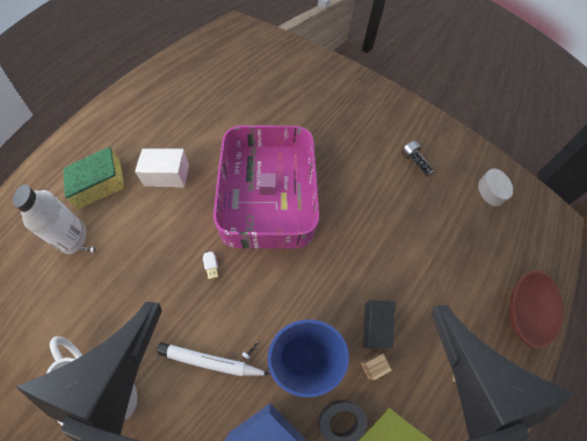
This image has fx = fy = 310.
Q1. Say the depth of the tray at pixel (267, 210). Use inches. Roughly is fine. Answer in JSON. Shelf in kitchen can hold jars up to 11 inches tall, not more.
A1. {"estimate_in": 16}

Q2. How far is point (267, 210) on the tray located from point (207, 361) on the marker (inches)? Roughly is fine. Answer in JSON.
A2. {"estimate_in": 8}

